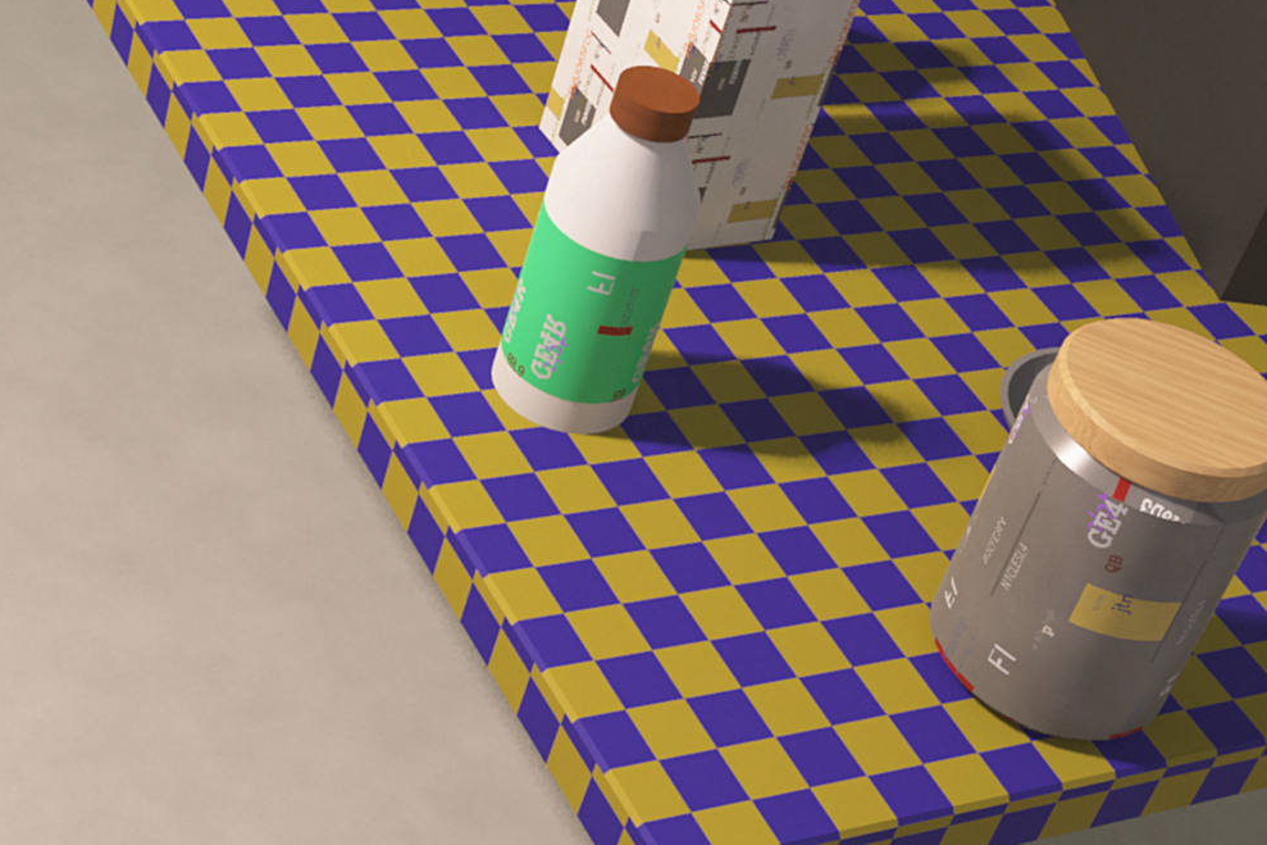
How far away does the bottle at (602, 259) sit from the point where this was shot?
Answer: 98.7cm
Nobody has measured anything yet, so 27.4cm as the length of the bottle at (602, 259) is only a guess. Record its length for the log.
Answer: 14.5cm
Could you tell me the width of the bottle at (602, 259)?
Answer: 5.4cm
